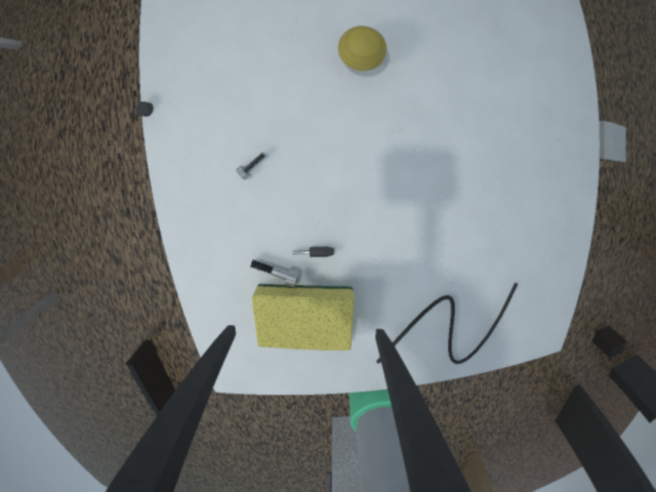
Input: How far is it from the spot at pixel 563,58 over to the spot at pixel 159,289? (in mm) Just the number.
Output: 1643
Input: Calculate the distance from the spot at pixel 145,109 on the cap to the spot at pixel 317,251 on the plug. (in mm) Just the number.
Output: 235
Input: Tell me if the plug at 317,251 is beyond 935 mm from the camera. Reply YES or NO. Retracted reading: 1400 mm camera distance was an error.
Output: NO.
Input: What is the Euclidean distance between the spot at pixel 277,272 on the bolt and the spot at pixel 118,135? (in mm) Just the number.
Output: 1325
